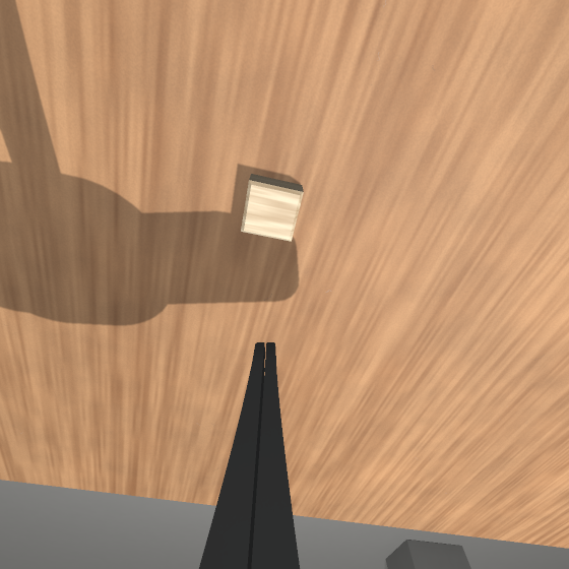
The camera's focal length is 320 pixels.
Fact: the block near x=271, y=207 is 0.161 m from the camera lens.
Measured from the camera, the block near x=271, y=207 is 0.161 m away.
